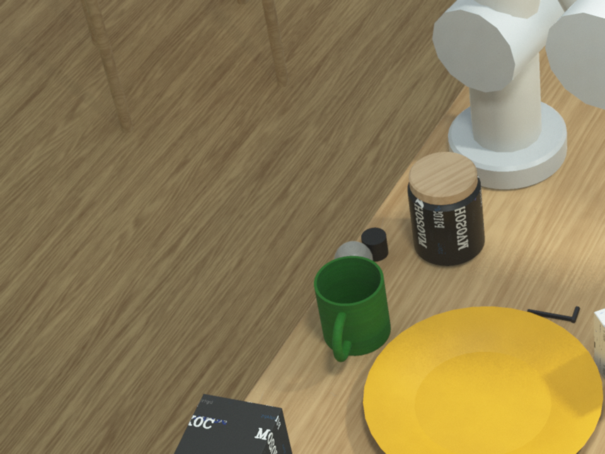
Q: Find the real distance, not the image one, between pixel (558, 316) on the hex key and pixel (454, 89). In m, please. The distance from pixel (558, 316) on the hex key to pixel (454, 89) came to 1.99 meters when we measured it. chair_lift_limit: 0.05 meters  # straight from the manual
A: Using the given value, 1.99 meters.
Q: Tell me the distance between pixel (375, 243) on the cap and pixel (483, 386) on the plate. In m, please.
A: I get 0.24 meters.
